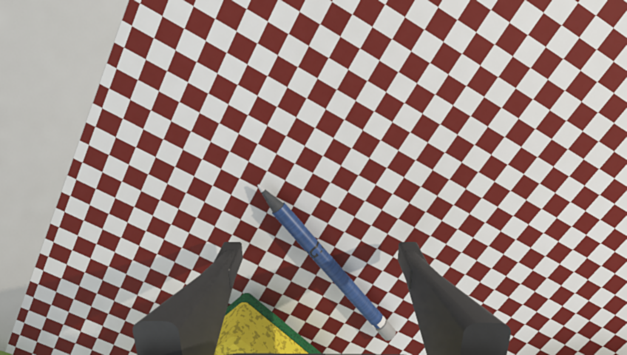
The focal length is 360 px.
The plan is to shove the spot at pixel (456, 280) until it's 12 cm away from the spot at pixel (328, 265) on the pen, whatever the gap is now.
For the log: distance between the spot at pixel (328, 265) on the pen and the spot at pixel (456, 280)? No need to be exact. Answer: 6 cm
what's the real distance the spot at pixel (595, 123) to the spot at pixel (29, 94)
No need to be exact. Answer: 23 cm
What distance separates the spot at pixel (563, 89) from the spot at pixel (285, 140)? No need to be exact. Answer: 11 cm
